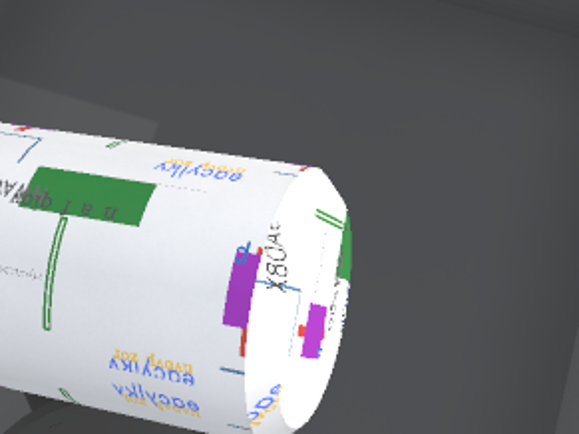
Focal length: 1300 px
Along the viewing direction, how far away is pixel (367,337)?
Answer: Pixel (367,337) is at a depth of 47.2 centimetres.
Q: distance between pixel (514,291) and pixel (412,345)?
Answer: In the real scene, pixel (514,291) and pixel (412,345) are separated by 4.4 centimetres, point to point.
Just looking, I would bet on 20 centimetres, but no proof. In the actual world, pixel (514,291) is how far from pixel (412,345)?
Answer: Going straight from pixel (514,291) to pixel (412,345) covers 4.4 centimetres.
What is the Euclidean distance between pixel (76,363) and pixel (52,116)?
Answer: From pixel (76,363) to pixel (52,116) it is 19.7 centimetres.
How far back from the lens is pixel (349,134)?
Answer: The distance from the camera to pixel (349,134) is 50.6 centimetres.
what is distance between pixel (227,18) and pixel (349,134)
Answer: In the real scene, pixel (227,18) and pixel (349,134) are separated by 7.1 centimetres, point to point.
